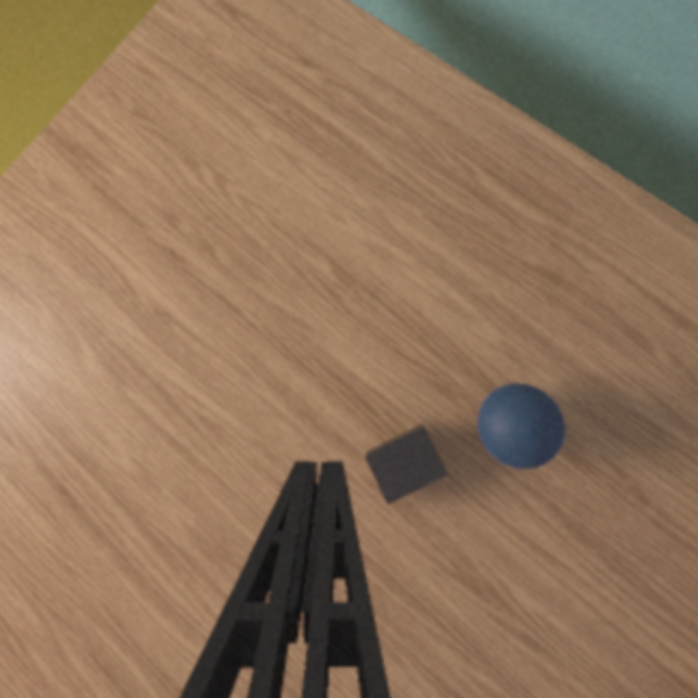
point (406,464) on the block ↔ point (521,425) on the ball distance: 7.8 cm.
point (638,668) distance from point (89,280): 46.2 cm.
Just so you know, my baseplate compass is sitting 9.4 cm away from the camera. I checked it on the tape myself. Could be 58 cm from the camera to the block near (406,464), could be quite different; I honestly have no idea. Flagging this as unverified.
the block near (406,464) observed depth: 30.3 cm.
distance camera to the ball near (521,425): 26.5 cm.
